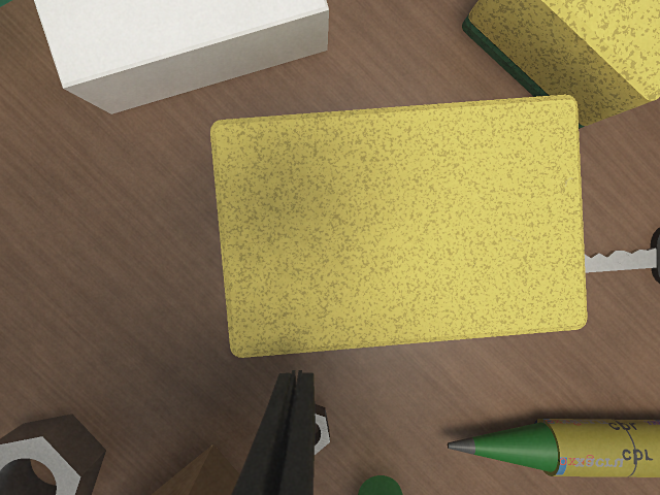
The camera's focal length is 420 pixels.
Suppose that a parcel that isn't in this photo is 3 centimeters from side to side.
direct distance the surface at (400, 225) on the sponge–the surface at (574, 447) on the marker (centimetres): 9.9
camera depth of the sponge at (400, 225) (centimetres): 12.3
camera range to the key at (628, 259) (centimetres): 15.4
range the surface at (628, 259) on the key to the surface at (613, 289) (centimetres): 1.2
